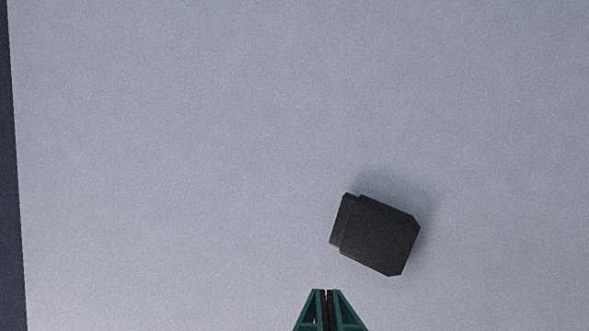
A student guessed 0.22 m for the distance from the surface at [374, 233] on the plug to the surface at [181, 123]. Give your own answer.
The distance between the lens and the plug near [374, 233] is 0.206 m.
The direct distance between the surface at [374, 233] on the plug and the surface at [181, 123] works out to 0.152 m.
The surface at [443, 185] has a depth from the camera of 0.194 m.
